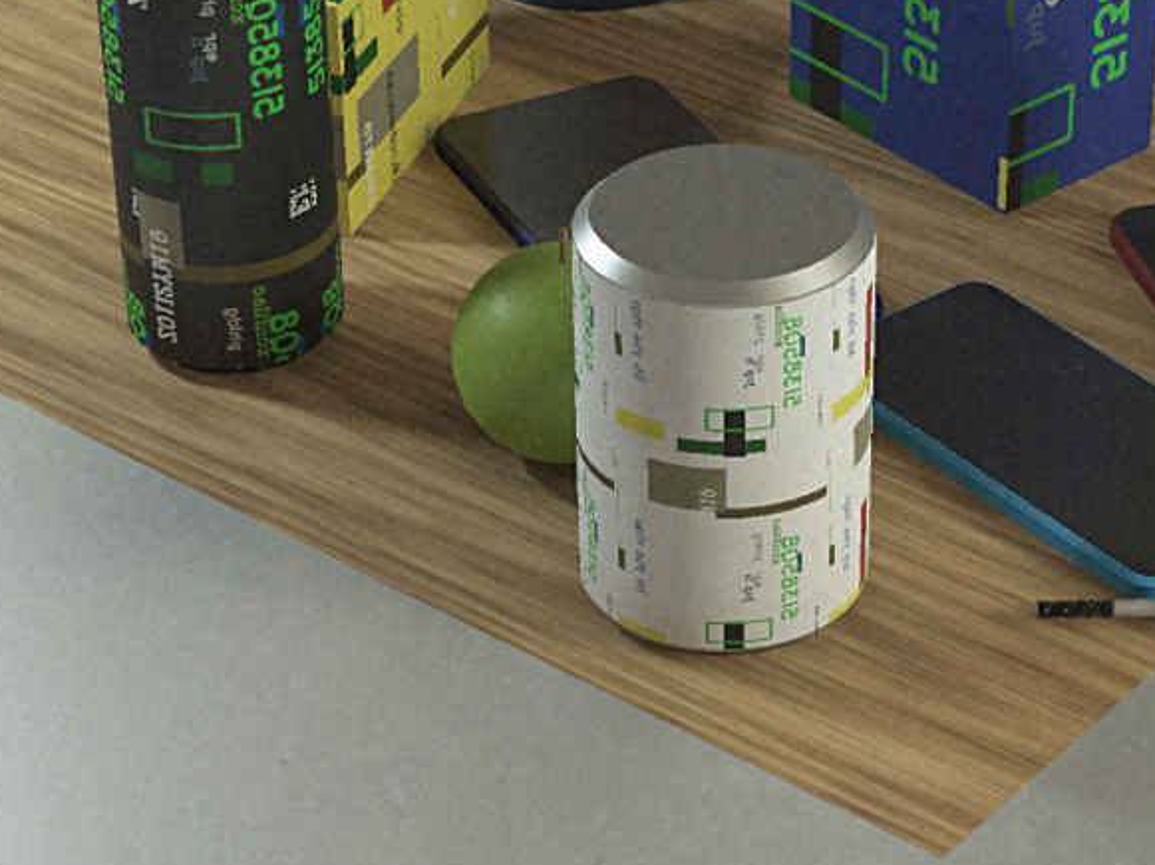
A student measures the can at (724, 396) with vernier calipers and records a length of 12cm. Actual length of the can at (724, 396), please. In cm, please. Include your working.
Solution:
True size ≈ 12.0 cm (given)
There's nothing to calculate: the length is 12.0 cm.
